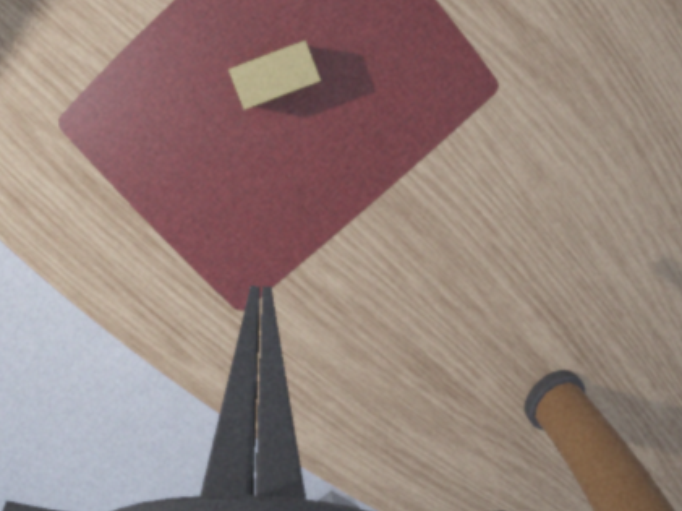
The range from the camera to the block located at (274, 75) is 414mm.
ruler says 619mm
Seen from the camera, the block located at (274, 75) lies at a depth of 619mm.
